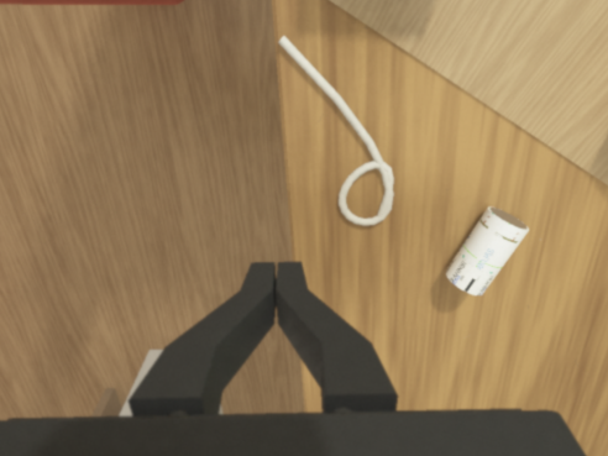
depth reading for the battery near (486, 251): 255 mm.
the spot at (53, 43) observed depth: 1052 mm.
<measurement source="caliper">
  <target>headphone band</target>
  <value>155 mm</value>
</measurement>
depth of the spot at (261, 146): 1166 mm.
